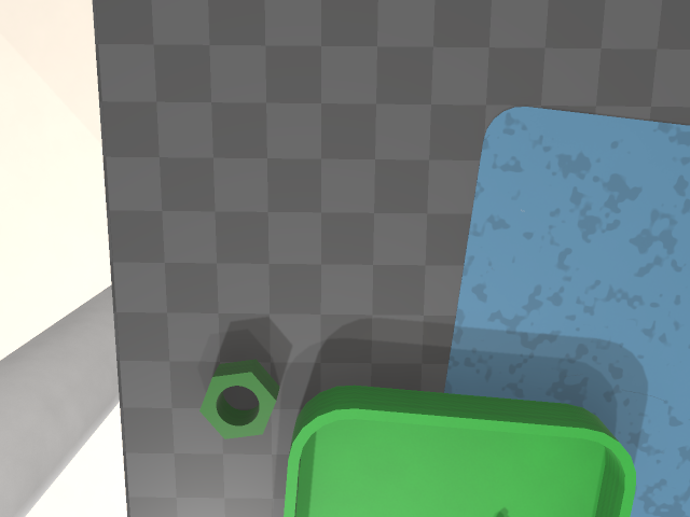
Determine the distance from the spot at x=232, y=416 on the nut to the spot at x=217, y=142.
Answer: 10.6 cm
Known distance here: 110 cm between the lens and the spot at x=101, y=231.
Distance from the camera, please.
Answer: 110 cm
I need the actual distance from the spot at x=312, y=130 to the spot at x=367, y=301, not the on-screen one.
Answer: 6.3 cm
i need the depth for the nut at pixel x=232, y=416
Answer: 23.3 cm
